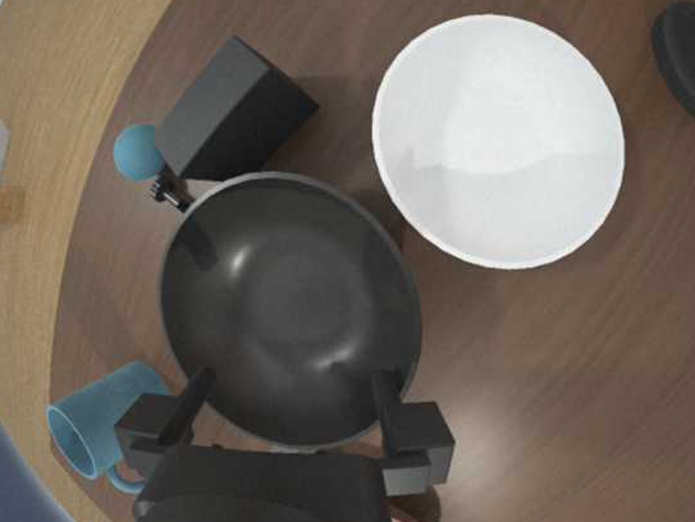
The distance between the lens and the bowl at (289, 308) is 0.225 m.
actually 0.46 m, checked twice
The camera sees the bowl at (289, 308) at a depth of 0.46 m.
